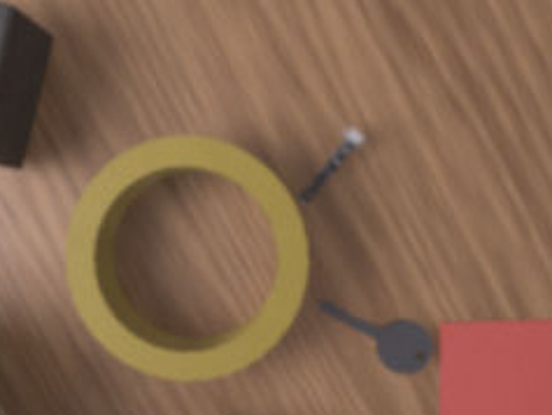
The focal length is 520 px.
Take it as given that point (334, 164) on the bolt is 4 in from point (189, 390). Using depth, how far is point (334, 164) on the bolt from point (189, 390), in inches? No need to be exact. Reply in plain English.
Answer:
Using the given value, 4 in.
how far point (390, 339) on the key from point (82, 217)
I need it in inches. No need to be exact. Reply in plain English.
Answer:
Straight line: 5 in.
